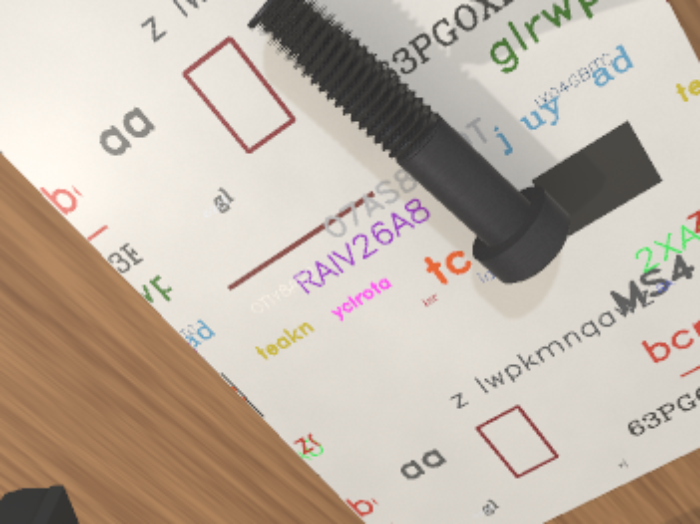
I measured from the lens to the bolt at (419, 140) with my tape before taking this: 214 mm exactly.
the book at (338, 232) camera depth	254 mm
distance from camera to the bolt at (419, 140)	214 mm
